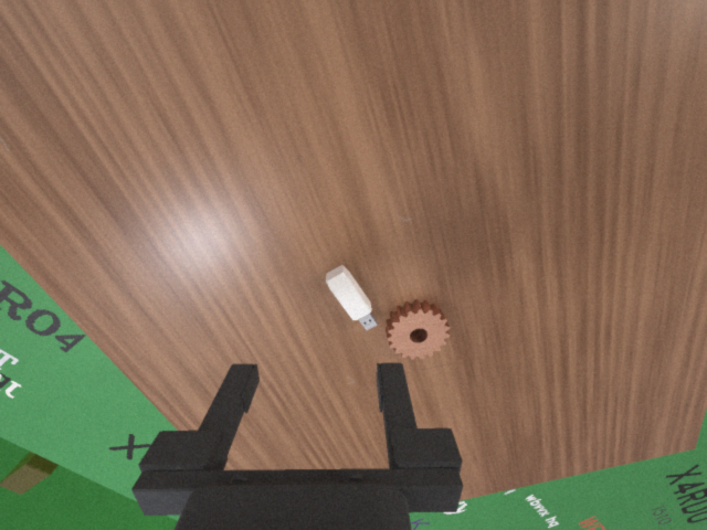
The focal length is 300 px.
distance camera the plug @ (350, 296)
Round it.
~0.17 m
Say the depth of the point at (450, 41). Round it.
~0.13 m
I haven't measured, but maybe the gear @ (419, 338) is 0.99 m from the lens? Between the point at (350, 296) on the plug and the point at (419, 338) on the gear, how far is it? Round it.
~0.06 m
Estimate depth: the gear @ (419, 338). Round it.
~0.2 m
